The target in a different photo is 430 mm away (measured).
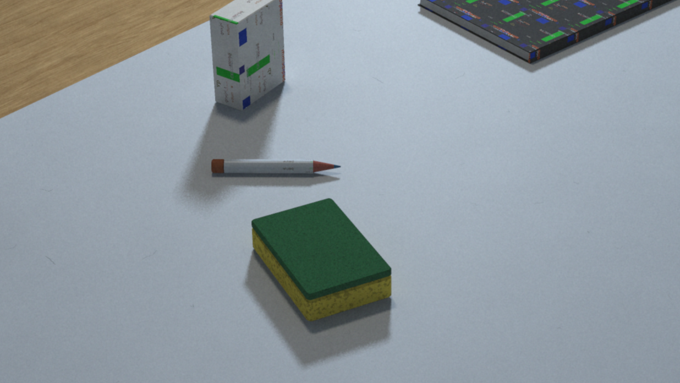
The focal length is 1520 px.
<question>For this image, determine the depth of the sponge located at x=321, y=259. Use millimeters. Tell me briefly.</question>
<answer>Relative to the camera, the sponge located at x=321, y=259 sits at a depth of 1121 mm.</answer>
